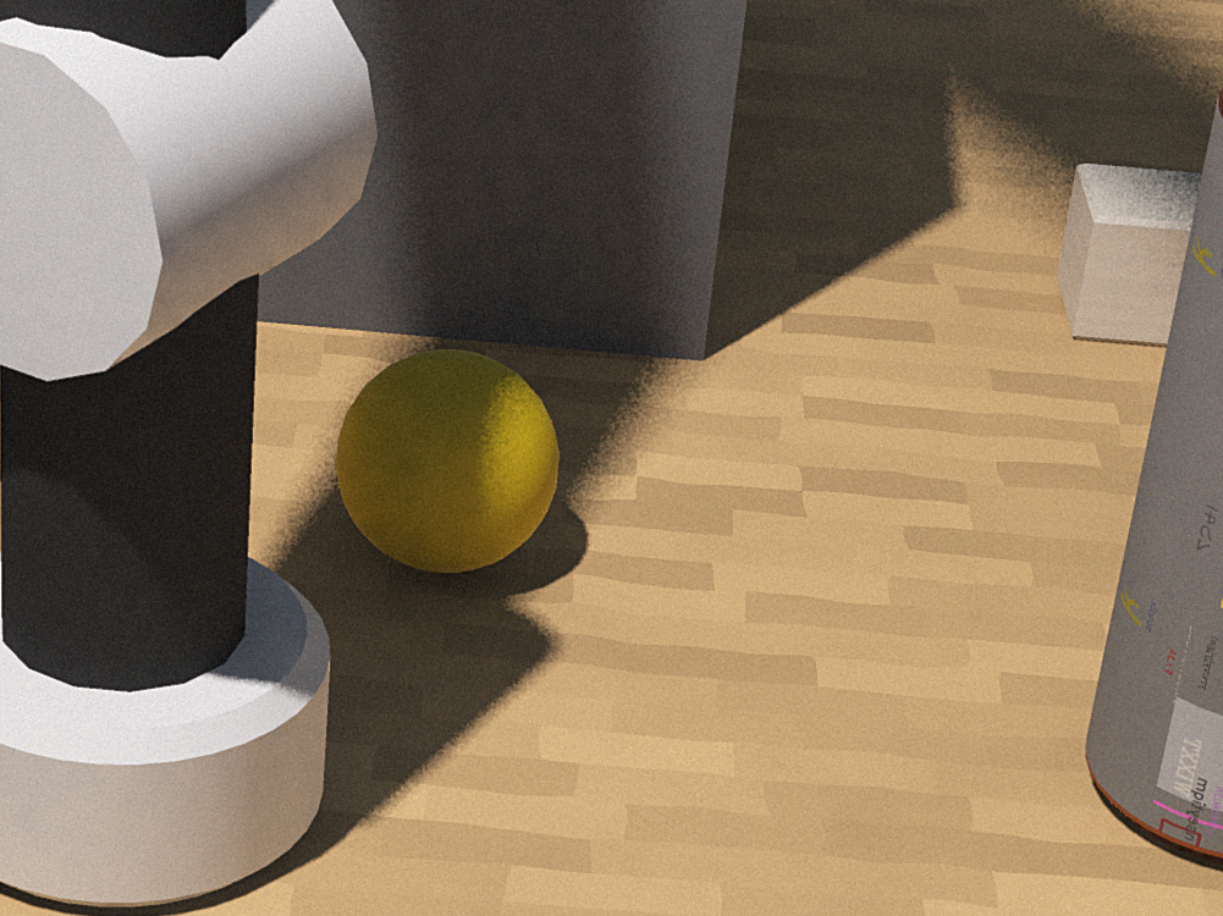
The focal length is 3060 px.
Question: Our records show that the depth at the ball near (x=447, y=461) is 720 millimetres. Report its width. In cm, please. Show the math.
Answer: Distance = 72.0 cm (from the question)
Edge pixels: (336, 461), (557, 461)
Size in pixels = 557 - 336 = 221 px
Actual size = distance · size in pixels / focal length = 72.0 · 221 / 3060 = 5.2 cm
